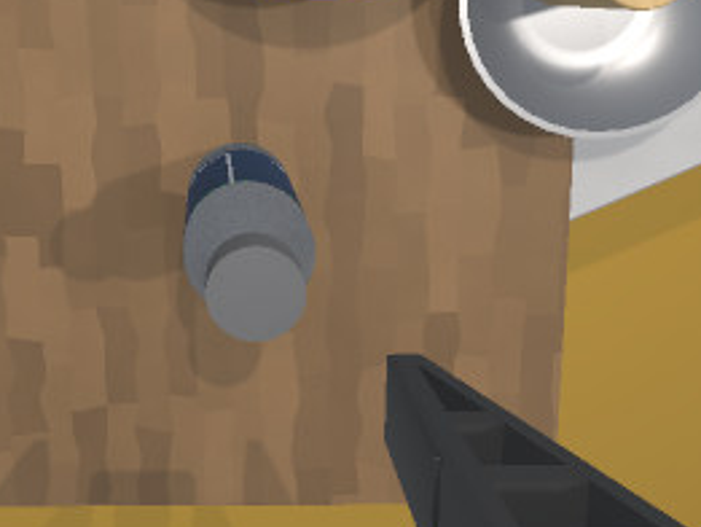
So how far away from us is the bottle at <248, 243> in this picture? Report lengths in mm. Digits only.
231

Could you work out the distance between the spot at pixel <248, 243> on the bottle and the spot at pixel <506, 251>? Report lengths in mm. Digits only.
170

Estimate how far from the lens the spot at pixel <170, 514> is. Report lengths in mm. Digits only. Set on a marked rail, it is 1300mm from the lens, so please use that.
1300

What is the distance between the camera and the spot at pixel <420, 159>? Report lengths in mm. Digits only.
353

